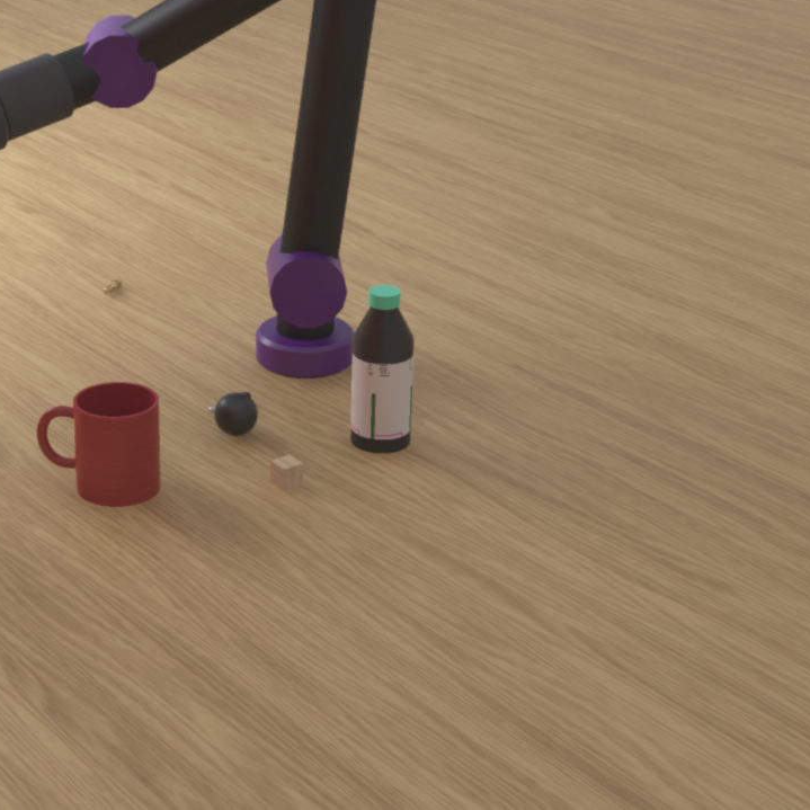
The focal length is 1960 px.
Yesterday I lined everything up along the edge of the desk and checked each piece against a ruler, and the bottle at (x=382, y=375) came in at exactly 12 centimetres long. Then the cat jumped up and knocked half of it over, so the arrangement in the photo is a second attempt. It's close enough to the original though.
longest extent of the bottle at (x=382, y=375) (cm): 12
